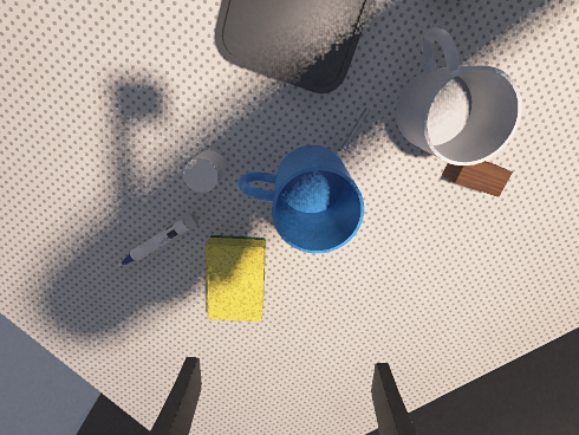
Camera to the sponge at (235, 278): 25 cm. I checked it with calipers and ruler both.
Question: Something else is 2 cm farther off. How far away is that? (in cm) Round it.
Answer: 27 cm.

